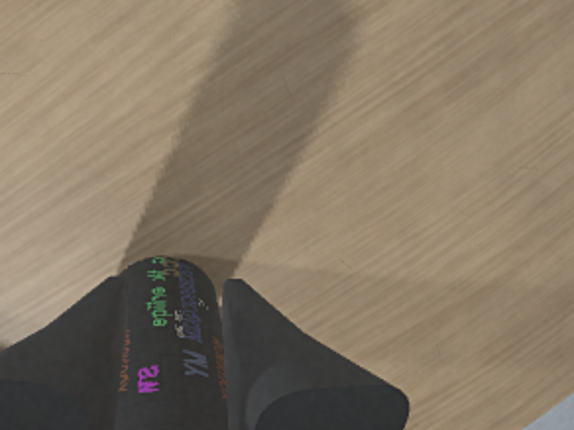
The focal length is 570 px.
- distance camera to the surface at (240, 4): 9 inches
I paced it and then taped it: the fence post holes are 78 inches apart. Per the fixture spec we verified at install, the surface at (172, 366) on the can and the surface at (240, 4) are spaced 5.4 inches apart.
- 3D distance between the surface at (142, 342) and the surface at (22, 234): 3.4 inches
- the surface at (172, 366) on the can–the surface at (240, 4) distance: 5.4 inches
